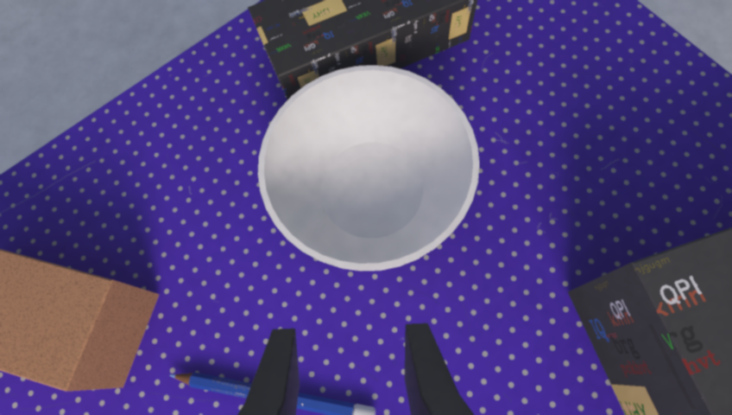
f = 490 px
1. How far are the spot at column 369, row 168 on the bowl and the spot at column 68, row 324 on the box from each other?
0.177 metres
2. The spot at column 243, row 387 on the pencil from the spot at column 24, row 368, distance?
0.102 metres
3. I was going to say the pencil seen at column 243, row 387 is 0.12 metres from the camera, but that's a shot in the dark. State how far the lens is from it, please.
0.259 metres
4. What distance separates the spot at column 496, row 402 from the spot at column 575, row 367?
0.046 metres
